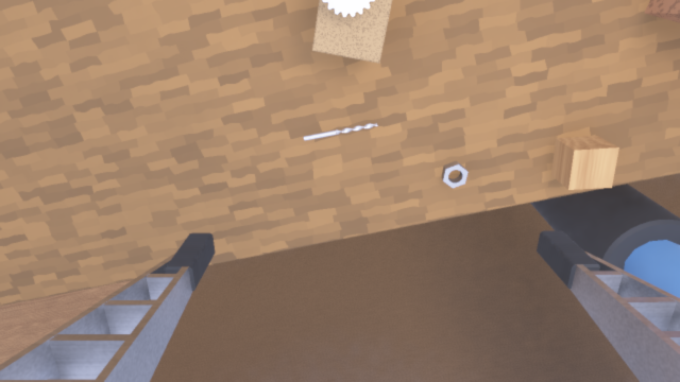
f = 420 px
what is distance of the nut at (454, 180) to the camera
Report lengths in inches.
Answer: 14.7
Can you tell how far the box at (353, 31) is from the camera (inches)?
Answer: 10.6
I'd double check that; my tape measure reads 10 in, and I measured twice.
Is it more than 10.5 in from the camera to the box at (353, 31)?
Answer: No.
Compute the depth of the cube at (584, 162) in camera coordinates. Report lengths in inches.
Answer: 12.3
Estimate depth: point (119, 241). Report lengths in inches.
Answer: 15.6
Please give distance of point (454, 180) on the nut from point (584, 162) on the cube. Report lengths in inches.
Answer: 3.8
